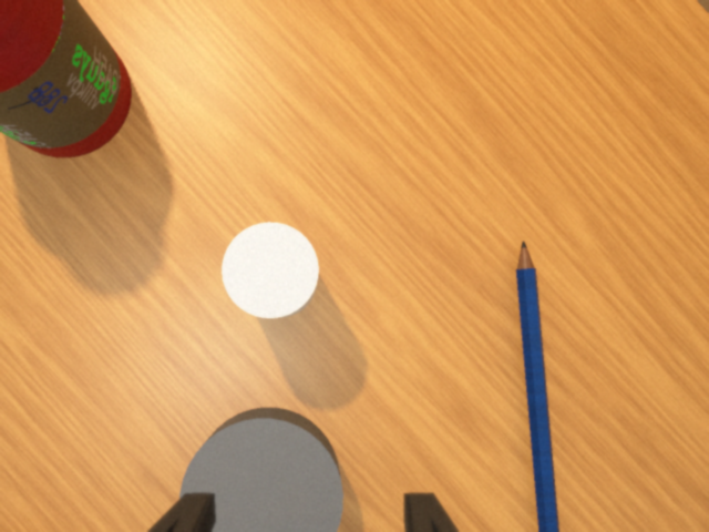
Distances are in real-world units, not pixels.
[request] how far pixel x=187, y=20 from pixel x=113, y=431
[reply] 15.5 cm
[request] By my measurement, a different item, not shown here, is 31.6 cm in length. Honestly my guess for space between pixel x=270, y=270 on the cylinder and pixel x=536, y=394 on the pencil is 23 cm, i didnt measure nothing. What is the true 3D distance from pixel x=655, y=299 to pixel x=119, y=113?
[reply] 21.3 cm
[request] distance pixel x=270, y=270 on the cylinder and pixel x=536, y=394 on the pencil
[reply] 11.4 cm
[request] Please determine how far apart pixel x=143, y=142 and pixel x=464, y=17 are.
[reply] 13.3 cm
